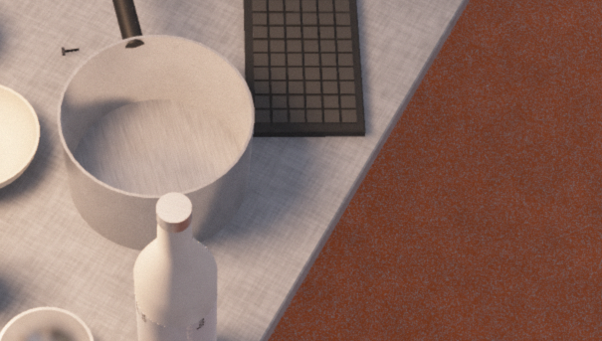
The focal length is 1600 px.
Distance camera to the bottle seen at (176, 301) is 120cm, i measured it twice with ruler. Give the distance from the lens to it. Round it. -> 120cm
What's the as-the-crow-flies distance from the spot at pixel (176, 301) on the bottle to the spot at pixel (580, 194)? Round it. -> 114cm
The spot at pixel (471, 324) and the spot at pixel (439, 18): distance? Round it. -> 66cm
